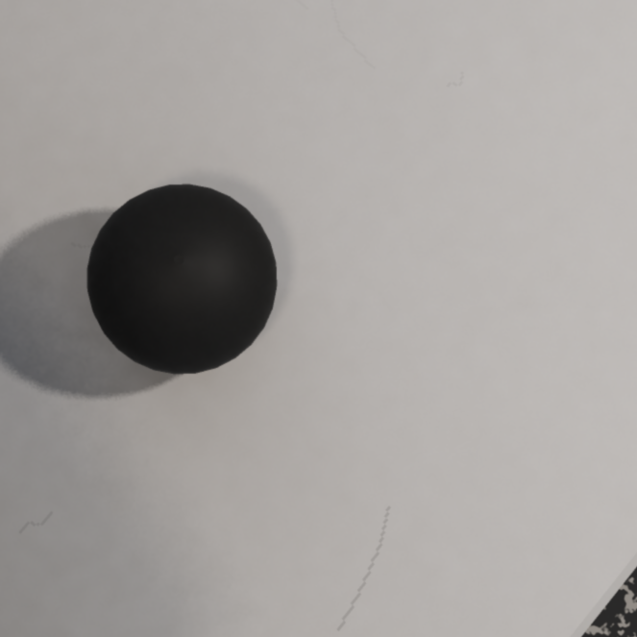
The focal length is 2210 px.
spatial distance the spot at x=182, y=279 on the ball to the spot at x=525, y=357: 3.3 inches
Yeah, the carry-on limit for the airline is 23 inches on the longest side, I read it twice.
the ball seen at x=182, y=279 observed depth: 17.4 inches
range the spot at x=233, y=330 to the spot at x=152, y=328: 0.7 inches
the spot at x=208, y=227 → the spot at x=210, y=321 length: 0.7 inches
